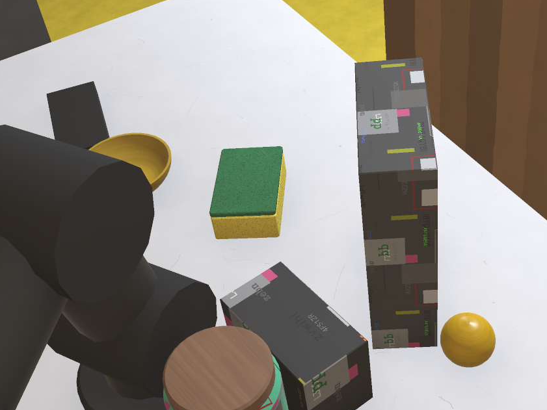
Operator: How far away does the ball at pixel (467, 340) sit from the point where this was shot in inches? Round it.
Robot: 28 in
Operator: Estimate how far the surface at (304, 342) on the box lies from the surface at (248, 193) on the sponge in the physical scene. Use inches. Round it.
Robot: 10 in
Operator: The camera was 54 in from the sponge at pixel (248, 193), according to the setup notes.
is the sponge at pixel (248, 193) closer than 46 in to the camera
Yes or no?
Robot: no
